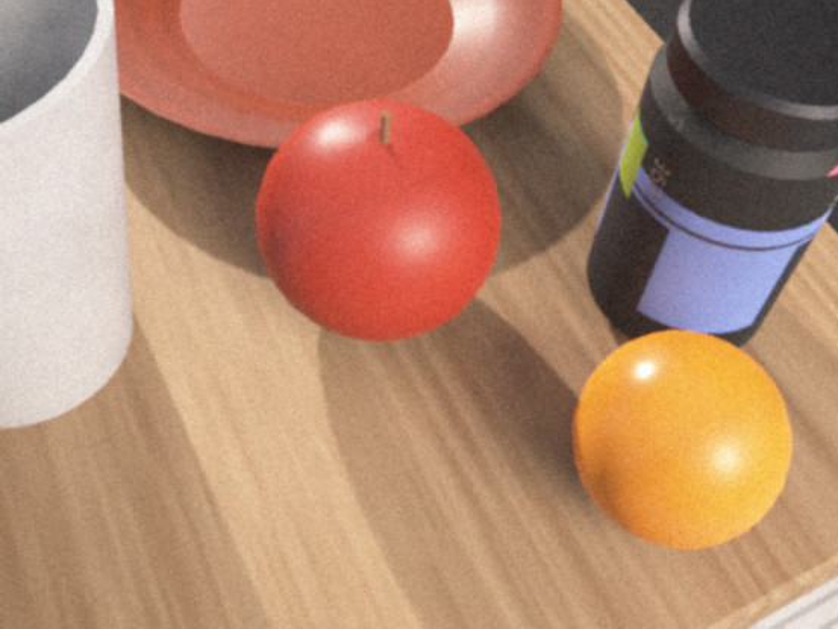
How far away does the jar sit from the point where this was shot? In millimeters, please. 239
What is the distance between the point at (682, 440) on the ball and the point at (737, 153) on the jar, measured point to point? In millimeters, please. 71
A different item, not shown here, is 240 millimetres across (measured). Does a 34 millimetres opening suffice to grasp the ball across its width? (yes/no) No.
